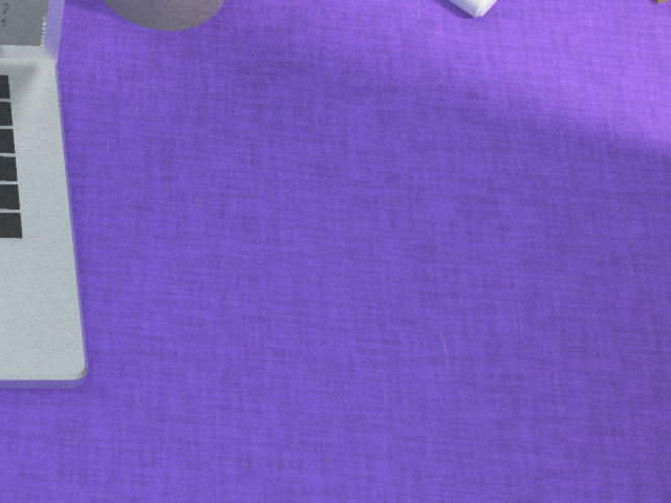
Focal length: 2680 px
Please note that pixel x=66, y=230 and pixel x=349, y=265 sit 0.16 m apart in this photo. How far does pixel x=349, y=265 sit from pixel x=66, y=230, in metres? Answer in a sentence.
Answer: Pixel x=66, y=230 and pixel x=349, y=265 are 0.16 m apart.
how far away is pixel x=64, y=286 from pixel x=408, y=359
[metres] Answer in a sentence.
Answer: Taking depth into account, pixel x=408, y=359 and pixel x=64, y=286 are 0.19 m apart.
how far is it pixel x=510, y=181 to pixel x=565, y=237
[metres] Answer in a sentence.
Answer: The 3D distance between pixel x=510, y=181 and pixel x=565, y=237 comes to 0.05 m.
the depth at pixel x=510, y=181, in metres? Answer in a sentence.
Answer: Measured from the camera, pixel x=510, y=181 is 1.54 m away.
